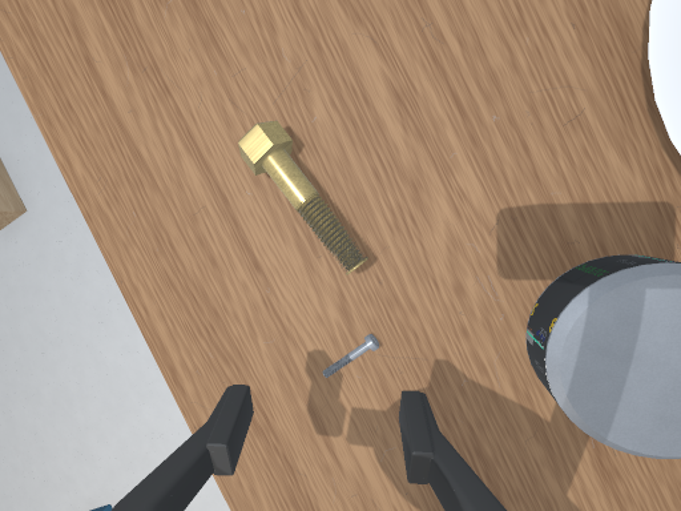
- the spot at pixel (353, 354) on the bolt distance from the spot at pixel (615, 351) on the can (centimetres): 12.1
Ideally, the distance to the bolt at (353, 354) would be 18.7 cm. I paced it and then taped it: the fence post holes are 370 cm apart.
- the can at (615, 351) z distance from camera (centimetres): 13.4
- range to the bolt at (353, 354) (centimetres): 18.9
